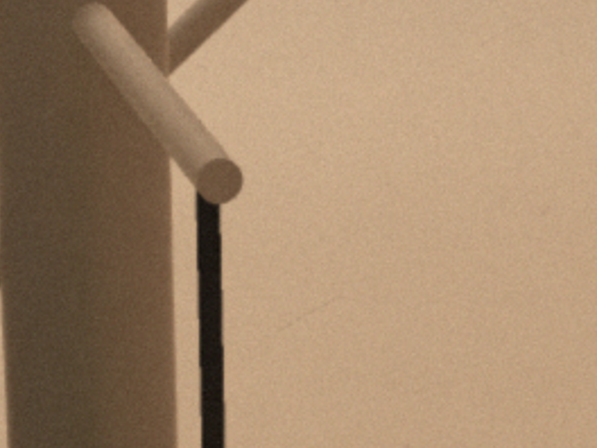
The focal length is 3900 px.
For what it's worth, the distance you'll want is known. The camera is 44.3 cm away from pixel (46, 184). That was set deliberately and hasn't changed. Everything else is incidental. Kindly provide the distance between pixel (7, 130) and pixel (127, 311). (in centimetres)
Approximately 2.5 cm
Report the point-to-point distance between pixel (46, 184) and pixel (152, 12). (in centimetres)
Approximately 2.3 cm
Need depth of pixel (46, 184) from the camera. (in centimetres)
44.3 cm
